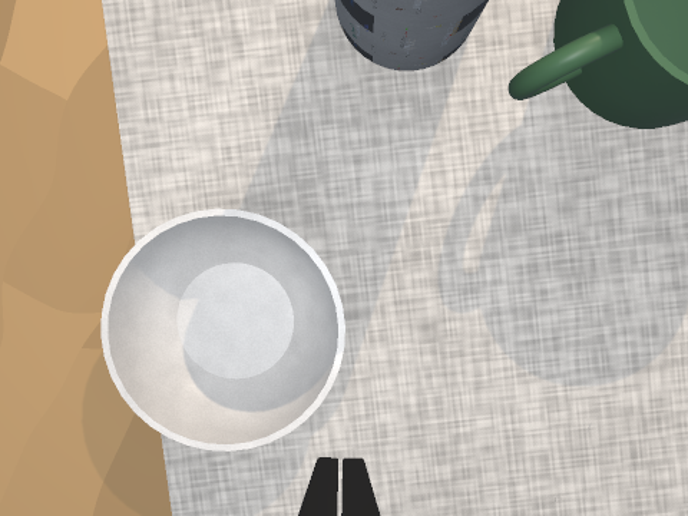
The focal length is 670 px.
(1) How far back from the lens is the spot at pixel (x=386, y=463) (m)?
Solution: 0.33
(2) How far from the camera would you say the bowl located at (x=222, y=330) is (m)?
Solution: 0.32
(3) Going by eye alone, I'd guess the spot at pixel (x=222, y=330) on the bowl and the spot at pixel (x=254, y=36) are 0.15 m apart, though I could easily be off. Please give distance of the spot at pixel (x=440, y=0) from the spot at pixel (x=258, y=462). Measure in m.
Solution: 0.23
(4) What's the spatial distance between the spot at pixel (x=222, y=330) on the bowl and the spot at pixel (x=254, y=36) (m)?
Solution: 0.14
